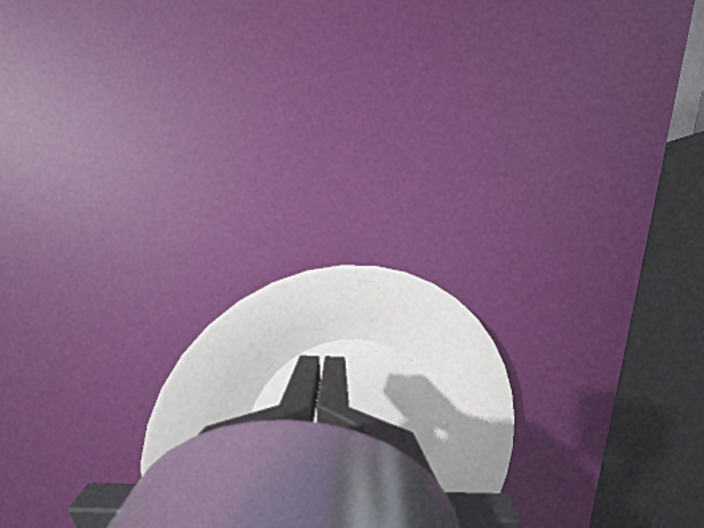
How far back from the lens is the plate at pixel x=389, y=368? It's roughly 0.171 m from the lens.
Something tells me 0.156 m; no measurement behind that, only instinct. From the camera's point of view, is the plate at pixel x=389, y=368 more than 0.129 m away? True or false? True
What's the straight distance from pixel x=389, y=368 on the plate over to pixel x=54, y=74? My estimate is 0.215 m.
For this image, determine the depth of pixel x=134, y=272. The camera is 0.145 m from pixel x=134, y=272.
